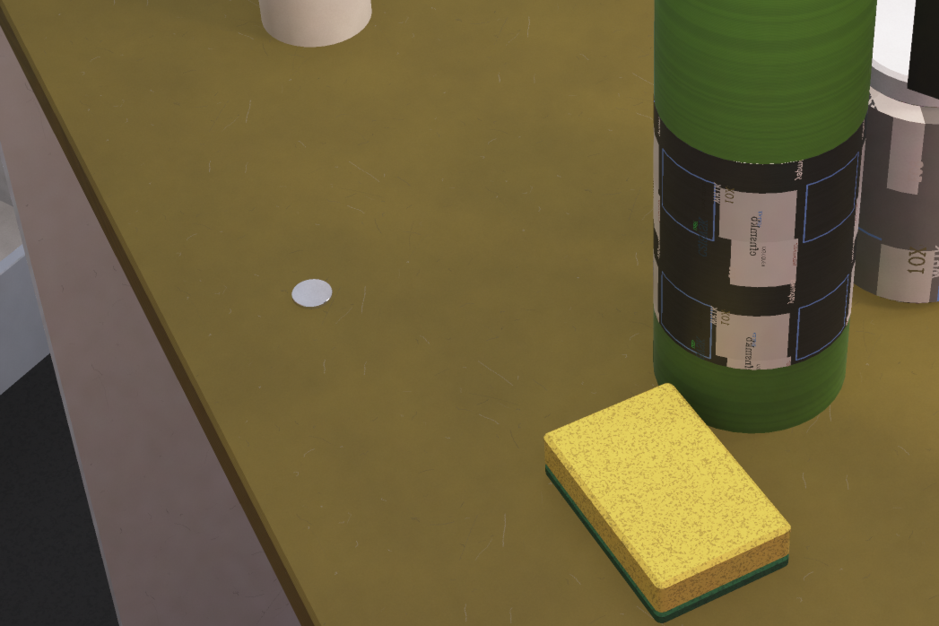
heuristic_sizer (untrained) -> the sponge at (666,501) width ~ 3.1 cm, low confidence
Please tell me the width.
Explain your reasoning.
Depth ≈ 93.9 cm
Opposite edges: (601, 548), (728, 453)
Span in the image = sqrt((728 - 601)^2 + (548 - 453)^2) = 159 px
Focal length ≈ 2240 px
Real span = depth * span in the image / focal length = 93.9 * 159 / 2240 = 6.7 cm
